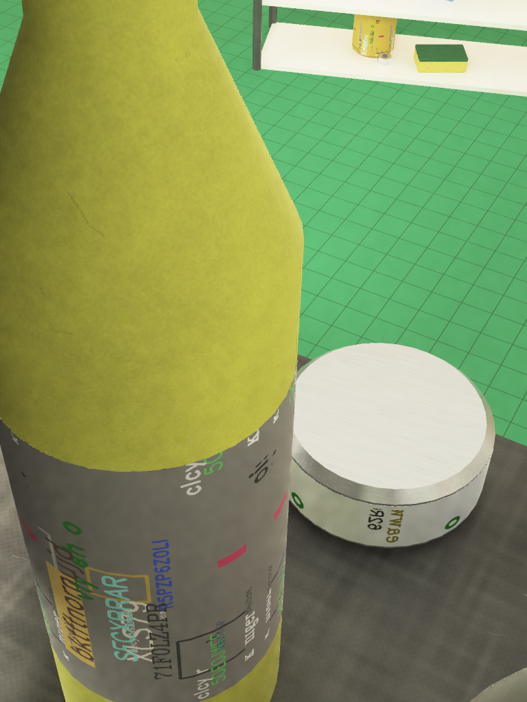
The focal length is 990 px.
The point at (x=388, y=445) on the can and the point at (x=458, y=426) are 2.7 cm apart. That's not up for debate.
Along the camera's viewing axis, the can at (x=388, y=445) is 34 cm out.
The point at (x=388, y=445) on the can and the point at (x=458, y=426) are 2.7 cm apart.
